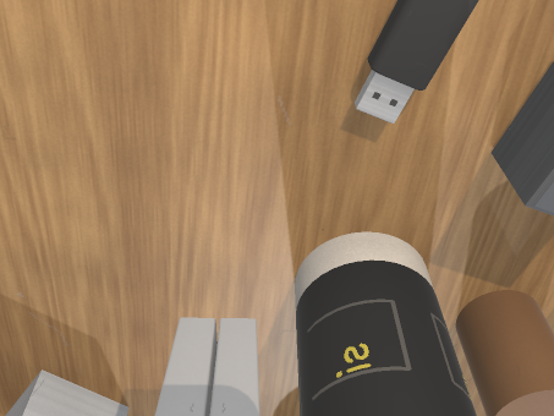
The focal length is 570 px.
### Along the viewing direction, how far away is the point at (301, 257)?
197 mm

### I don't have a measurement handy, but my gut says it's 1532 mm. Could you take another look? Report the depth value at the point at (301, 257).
197 mm

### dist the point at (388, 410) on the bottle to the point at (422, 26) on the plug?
93 mm

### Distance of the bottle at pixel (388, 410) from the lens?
133 mm

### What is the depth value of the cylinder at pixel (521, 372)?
177 mm

